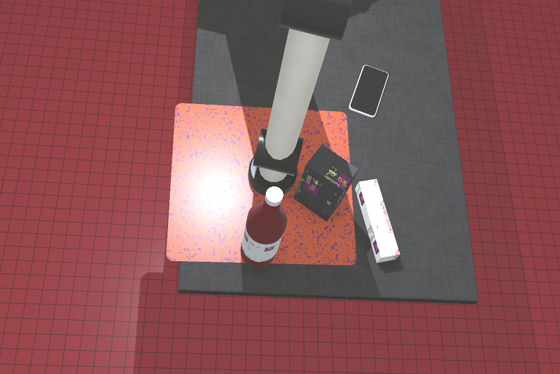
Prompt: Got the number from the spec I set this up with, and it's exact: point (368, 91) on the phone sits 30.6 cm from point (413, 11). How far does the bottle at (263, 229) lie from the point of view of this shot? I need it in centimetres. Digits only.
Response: 116.5

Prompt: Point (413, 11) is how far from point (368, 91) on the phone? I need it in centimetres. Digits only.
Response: 30.6

